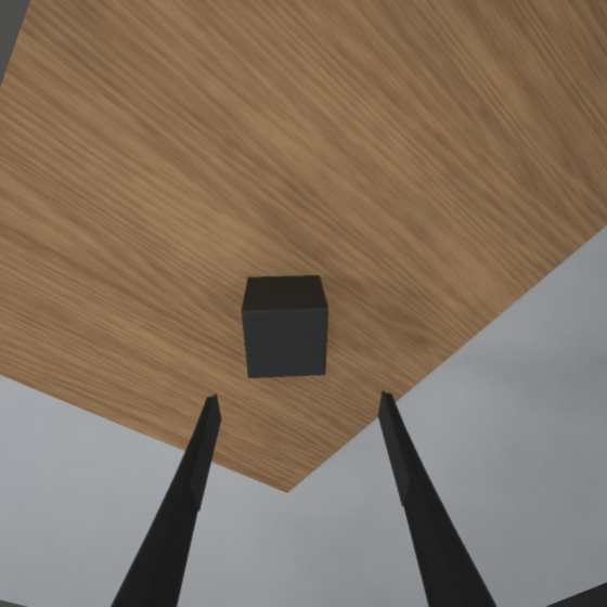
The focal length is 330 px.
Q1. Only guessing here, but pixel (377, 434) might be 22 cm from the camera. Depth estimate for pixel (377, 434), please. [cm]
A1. about 25.9 centimetres

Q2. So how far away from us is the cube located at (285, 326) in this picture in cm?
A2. about 15.6 centimetres

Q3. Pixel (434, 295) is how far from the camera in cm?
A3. about 20.1 centimetres

